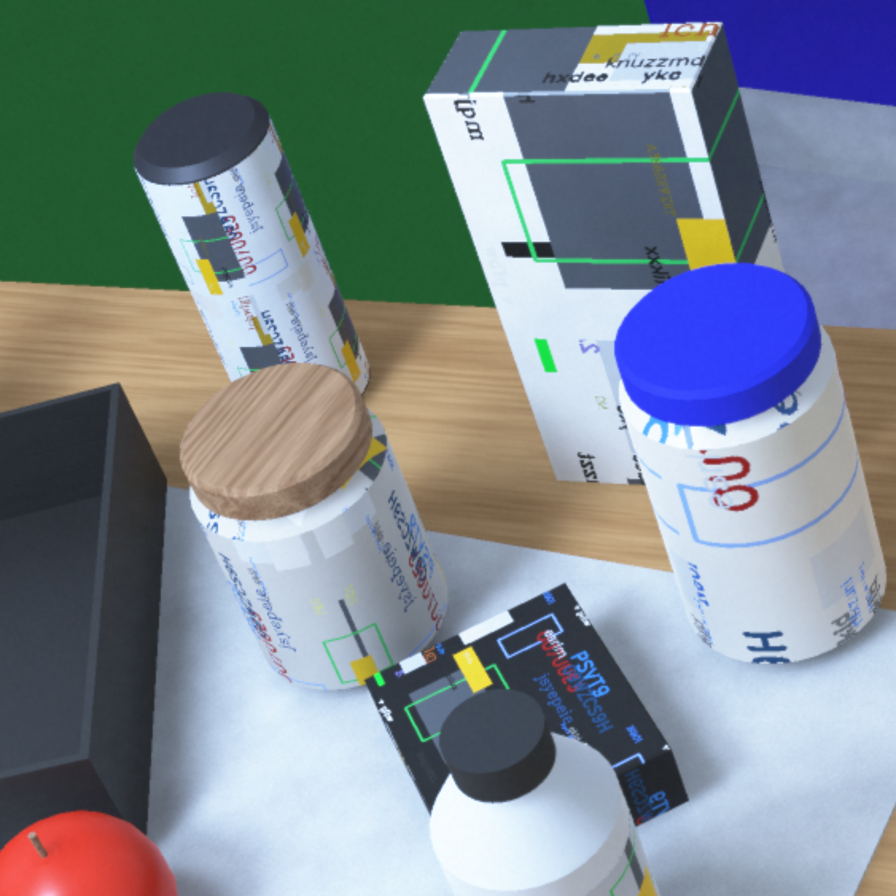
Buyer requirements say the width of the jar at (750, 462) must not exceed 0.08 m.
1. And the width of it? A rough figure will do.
about 0.07 m
